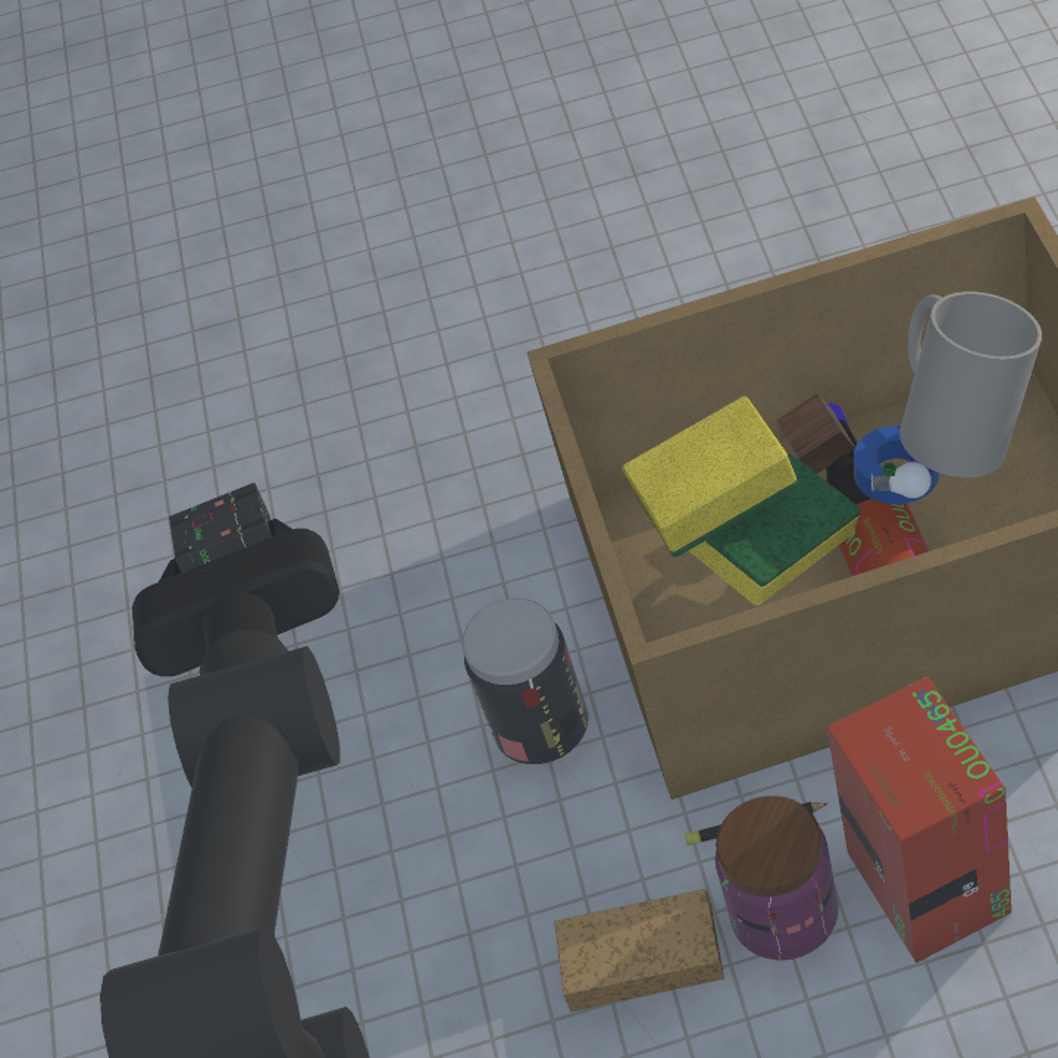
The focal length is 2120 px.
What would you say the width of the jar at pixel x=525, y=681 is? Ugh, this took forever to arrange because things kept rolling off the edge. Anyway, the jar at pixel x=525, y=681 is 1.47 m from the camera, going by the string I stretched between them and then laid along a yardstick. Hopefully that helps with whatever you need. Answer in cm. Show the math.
Depth: about 147.0 cm, as given
Endpoints: (478, 696), (571, 665)
Size in pixels = sqrt((571 - 478)^2 + (696 - 665)^2) = 98 px
Physical size = depth * size in pixels / focal length = 147.0 * 98 / 2120 = 6.8 cm
